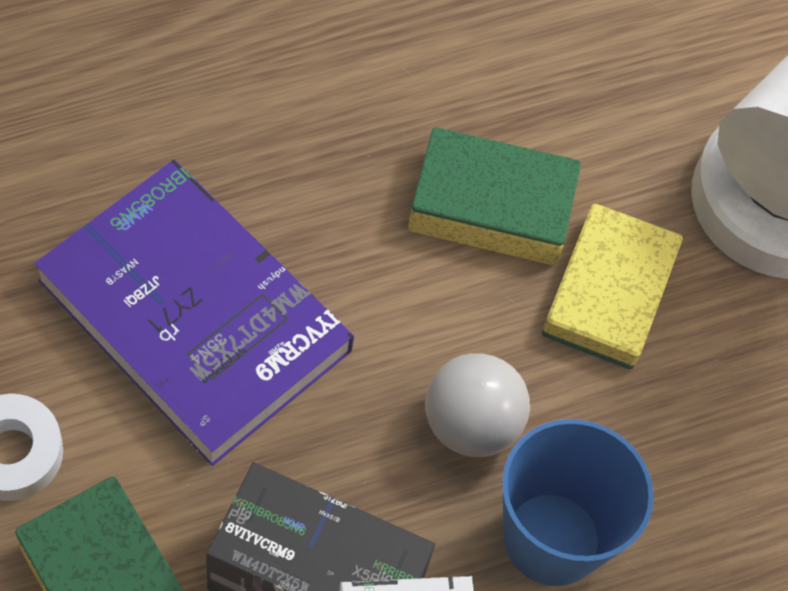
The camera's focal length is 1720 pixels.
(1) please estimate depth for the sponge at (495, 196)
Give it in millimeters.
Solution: 1179 millimeters.
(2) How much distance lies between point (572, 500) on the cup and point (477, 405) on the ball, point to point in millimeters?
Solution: 97 millimeters.
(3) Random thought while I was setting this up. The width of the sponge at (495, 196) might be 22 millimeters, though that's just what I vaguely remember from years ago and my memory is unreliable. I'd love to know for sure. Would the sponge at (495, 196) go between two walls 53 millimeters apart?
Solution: Nope.
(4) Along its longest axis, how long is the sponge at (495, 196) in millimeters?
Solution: 105 millimeters.
